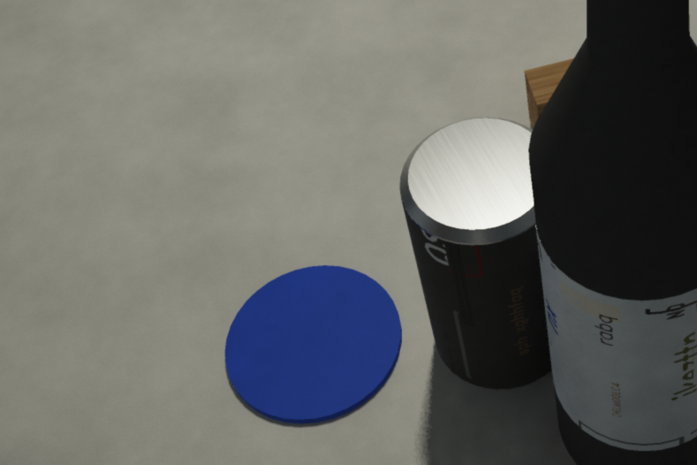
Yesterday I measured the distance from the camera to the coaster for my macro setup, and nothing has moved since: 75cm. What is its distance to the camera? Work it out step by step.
Depth ≈ 75.0 cm (your figure)
There's nothing to calculate: the depth is 75.0 cm.
